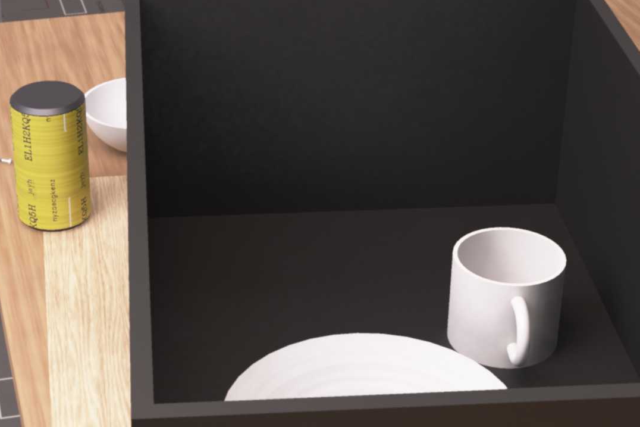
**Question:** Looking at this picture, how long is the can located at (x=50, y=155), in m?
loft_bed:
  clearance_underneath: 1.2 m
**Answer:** 0.13 m

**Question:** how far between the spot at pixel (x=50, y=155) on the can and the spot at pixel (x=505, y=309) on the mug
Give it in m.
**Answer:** 0.42 m

